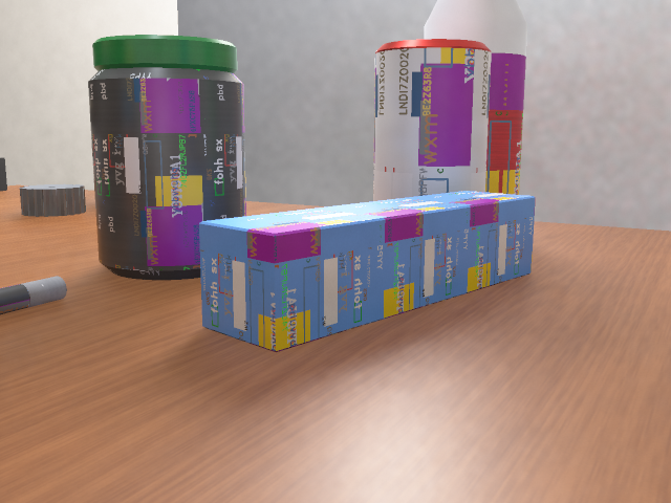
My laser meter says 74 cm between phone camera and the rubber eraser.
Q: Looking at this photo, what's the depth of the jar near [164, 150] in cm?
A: ~32 cm.
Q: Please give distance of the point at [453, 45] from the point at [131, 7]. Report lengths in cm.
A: ~340 cm.
